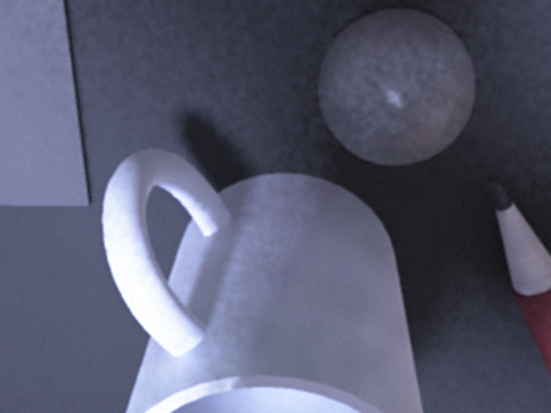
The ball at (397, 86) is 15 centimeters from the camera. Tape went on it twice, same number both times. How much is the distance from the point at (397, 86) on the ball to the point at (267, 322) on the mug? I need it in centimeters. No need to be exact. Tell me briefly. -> 5 centimeters
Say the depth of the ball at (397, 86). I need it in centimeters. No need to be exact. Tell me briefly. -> You said it's 15 centimeters.
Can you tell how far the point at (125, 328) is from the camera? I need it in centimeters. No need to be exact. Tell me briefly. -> 22 centimeters from the camera.
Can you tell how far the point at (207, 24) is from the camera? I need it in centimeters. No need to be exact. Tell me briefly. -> 18 centimeters from the camera.
